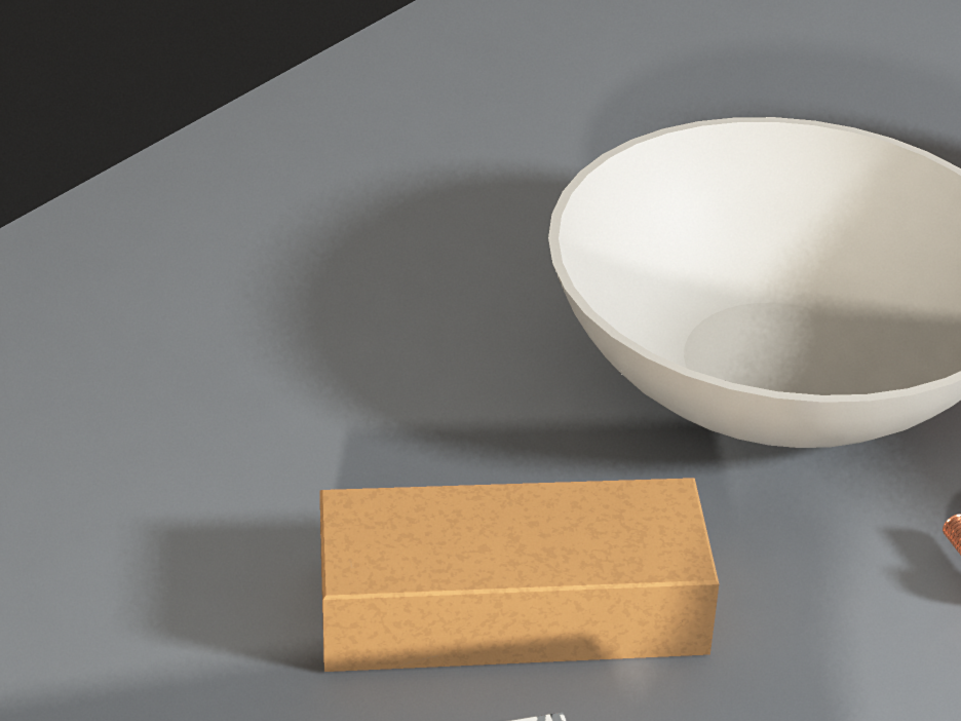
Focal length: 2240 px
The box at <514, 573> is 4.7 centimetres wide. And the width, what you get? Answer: 4.7 centimetres
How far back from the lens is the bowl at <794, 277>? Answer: approx. 70.4 centimetres
